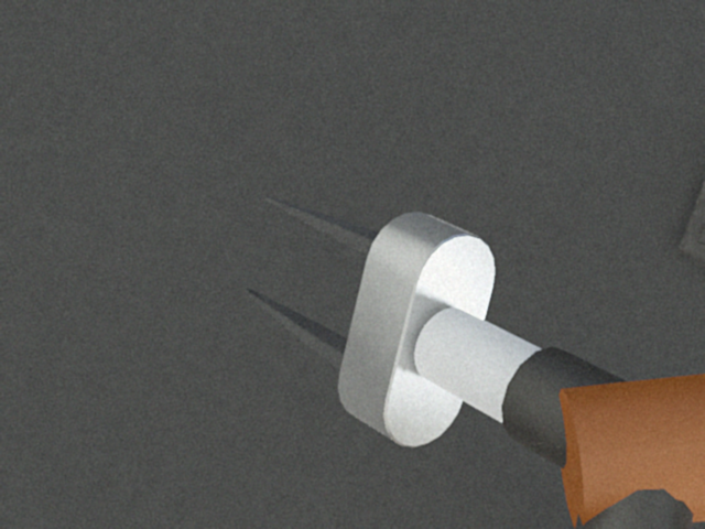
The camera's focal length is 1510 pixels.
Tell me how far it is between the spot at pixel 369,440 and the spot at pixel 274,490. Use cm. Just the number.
7.9
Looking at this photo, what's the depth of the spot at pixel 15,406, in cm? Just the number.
112.4
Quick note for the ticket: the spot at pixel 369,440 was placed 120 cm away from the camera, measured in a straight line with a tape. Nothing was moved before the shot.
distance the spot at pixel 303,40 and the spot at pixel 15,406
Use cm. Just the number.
37.7
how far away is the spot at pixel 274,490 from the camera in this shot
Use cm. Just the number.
119.5
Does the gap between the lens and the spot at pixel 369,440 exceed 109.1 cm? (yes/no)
yes
